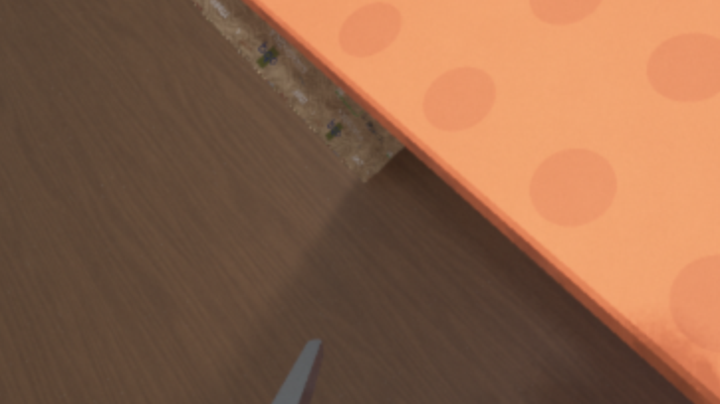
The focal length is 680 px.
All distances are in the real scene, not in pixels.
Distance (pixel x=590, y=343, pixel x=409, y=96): 68.5 centimetres.
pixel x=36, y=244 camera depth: 135.6 centimetres.
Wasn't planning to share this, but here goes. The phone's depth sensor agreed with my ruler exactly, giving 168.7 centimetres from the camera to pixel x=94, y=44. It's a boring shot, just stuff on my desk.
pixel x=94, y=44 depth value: 168.7 centimetres.
